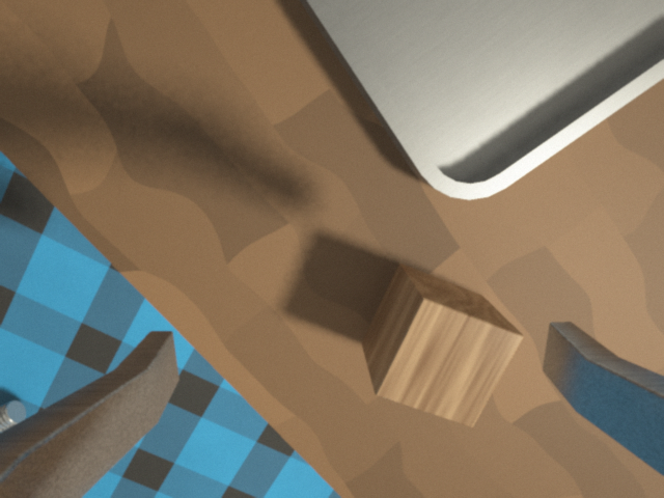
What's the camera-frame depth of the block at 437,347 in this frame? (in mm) Around 154 mm.
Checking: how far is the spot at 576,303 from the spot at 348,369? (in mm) Around 101 mm.
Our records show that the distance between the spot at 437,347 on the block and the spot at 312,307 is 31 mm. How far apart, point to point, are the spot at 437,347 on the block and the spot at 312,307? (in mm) Straight line: 31 mm.
